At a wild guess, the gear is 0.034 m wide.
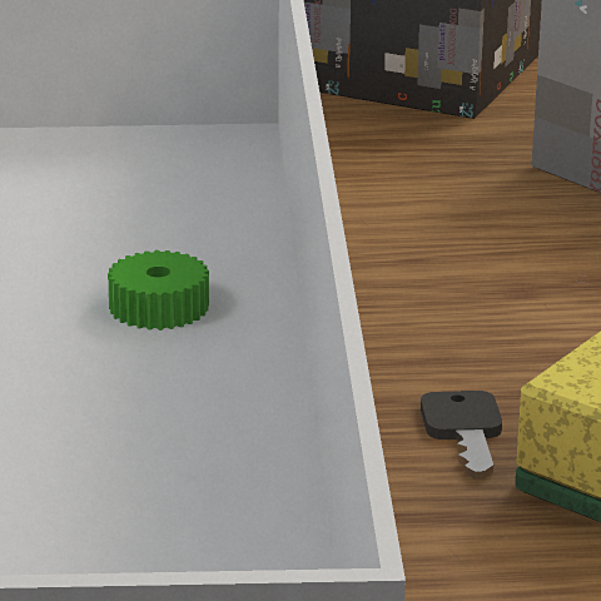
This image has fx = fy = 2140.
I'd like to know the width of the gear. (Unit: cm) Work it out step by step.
Distance ≈ 63.7 cm
Edges: (109, 290), (208, 290)
Apparent size = 208 - 109 = 99 px
Physical size = distance · apparent size / focal length = 63.7 · 99 / 2140 = 2.9 cm
